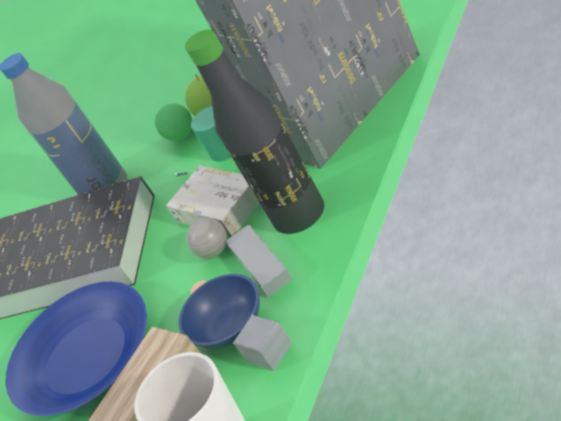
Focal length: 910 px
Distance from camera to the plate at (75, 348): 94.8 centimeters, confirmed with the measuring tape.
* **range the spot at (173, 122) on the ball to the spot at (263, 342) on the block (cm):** 40
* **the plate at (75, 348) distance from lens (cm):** 94.8
